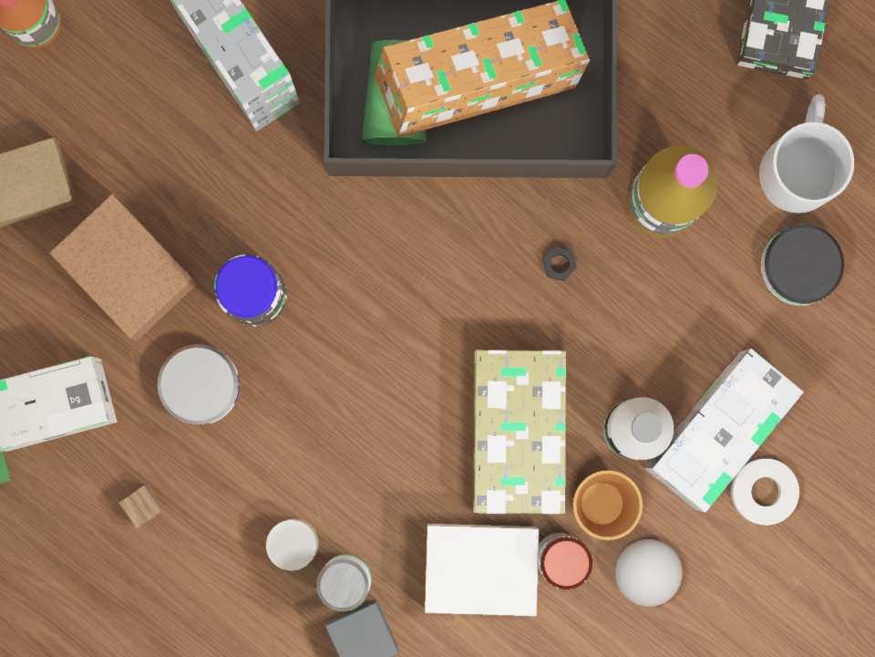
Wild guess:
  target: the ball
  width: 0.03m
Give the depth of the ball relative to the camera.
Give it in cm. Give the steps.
True size ≈ 6.8 cm
Edges: (615, 573), (681, 573)
Size in the image = 681 - 615 = 66 px
Focal length ≈ 2390 px
Distance from the camera = focal length × true size / size in the image = 2390 × 6.8 / 66 = 246.2 cm
